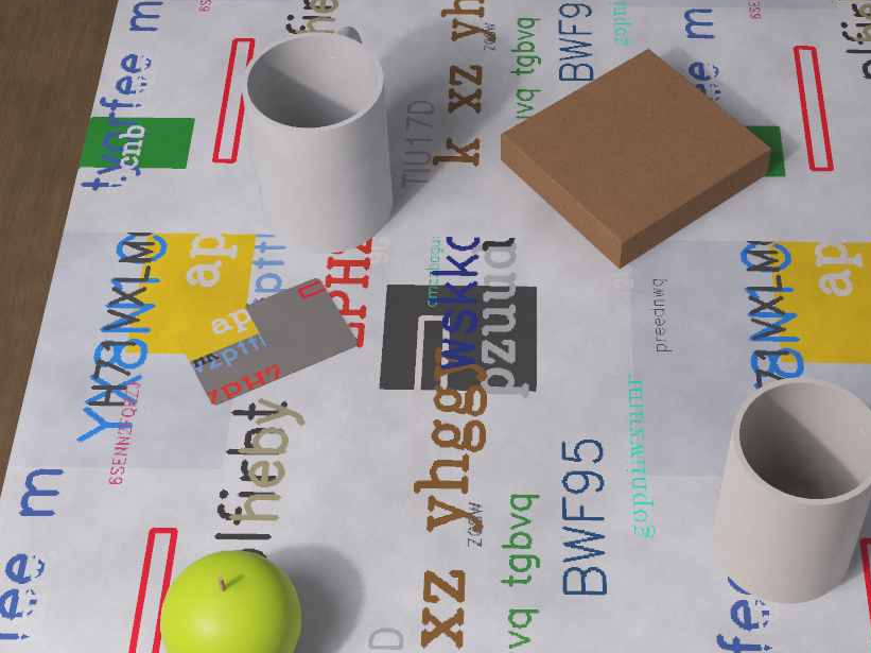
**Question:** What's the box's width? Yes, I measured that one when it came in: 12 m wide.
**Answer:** 12 m can't be right. It looks like about 12 centimeters.

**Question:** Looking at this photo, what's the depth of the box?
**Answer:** Close to 97.4 centimeters.

